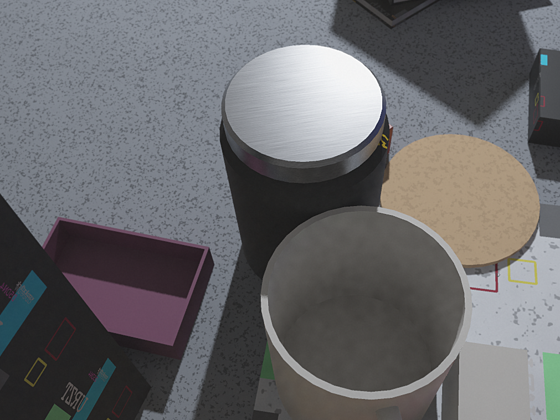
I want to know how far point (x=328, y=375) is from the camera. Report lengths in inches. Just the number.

13.1

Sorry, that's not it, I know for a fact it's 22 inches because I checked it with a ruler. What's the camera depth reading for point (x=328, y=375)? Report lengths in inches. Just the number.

22

